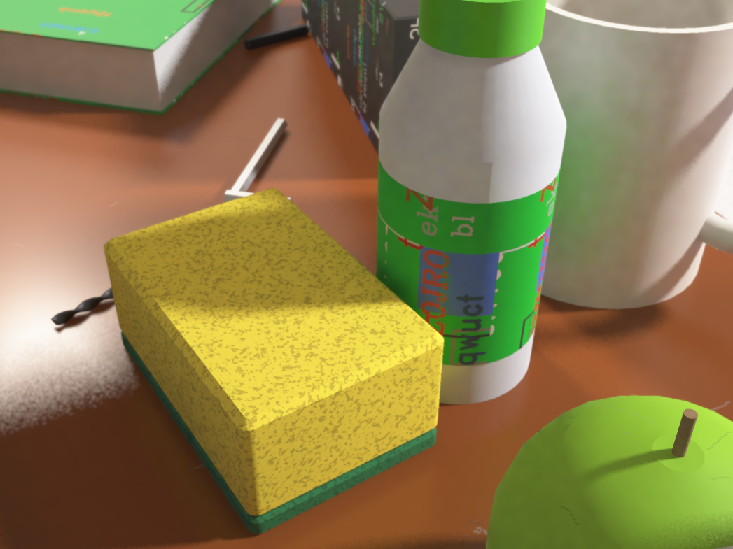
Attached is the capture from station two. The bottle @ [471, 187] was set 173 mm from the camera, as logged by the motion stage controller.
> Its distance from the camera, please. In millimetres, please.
The range from the camera to the bottle @ [471, 187] is 173 mm.
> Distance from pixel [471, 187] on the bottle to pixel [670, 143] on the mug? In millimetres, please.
The Euclidean distance from pixel [670, 143] on the mug to pixel [471, 187] on the bottle measures 63 mm.
